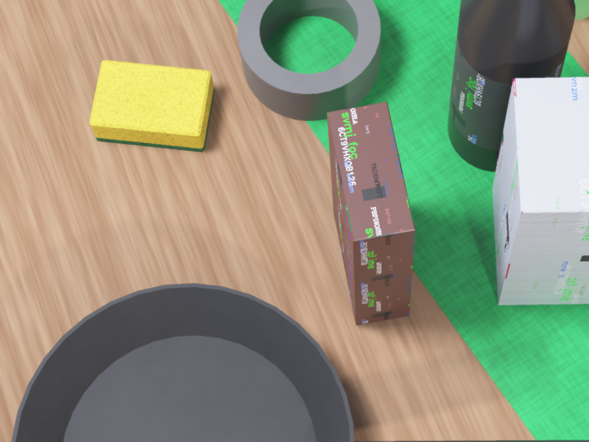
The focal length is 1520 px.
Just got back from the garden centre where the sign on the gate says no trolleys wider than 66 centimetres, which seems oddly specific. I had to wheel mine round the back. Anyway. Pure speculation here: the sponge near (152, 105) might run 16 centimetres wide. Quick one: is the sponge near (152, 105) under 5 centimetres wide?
No

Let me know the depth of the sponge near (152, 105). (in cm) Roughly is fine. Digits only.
116

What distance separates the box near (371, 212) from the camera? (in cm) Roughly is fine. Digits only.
96

